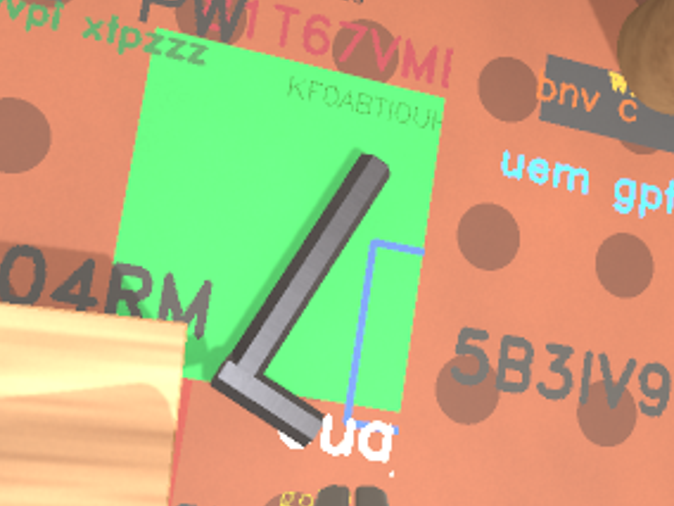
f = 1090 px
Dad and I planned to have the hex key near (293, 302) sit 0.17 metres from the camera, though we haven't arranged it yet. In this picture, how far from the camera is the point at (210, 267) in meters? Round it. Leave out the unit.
0.21

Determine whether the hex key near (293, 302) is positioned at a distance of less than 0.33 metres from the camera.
Yes

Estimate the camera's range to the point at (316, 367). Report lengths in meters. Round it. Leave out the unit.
0.22

